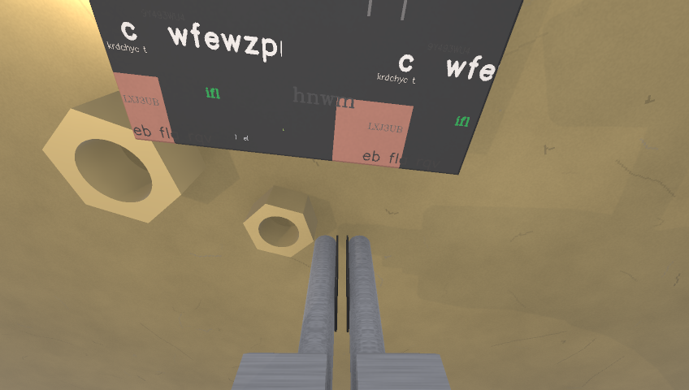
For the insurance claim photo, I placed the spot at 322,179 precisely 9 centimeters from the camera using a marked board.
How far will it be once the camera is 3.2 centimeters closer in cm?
5.8
